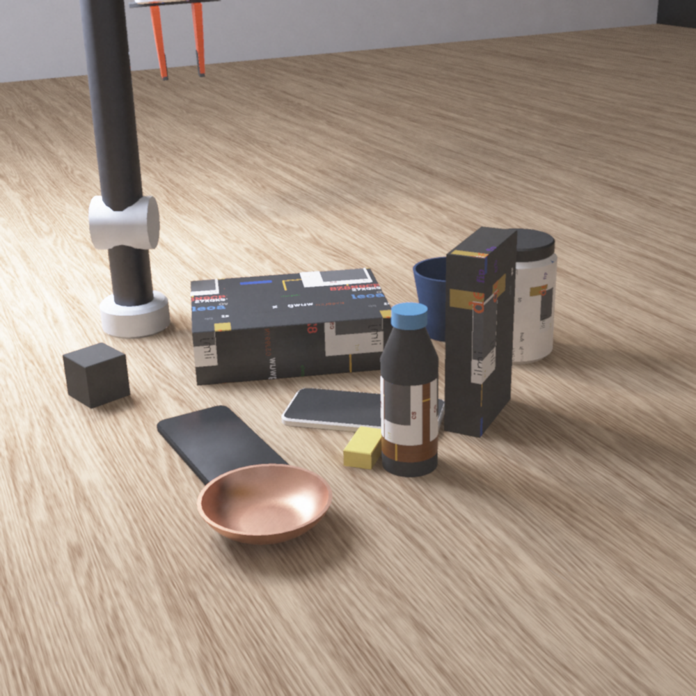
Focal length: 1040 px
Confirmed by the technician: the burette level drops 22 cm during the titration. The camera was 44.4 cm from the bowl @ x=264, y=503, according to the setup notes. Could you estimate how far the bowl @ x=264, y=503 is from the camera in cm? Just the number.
44.4
